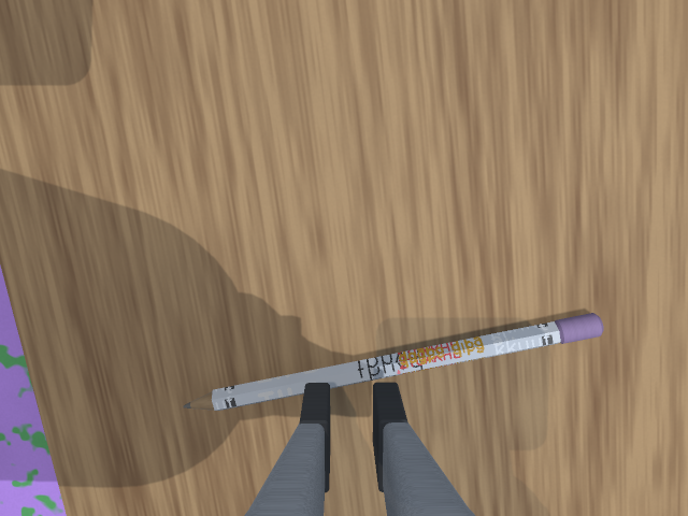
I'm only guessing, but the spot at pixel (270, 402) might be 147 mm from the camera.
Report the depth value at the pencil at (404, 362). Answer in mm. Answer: About 153 mm.
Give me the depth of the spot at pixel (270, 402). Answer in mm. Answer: It's 164 mm away.
